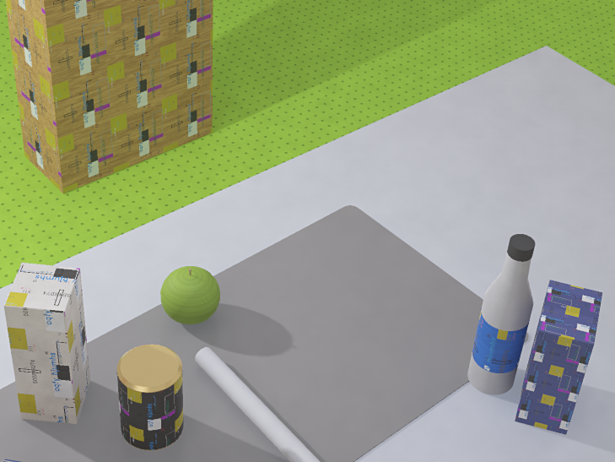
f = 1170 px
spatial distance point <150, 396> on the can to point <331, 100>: 2.12 metres
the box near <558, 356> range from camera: 1.36 metres
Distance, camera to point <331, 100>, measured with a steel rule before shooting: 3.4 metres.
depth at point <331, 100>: 3.4 metres
